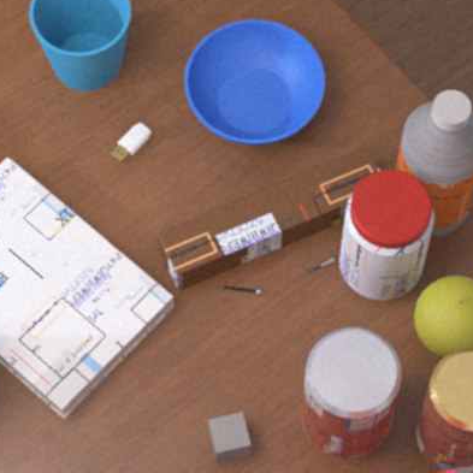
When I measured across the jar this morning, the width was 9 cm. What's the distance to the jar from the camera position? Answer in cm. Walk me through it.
Physical size = 9.0 cm, as given
Edges: (344, 228), (429, 240)
Size in pixels = √((429 − 344)² + (240 − 228)²) = 86 px
Focal length ≈ 1840 px
Depth = focal length × physical size / size in pixels = 1840 × 9.0 / 86 = 192.6 cm
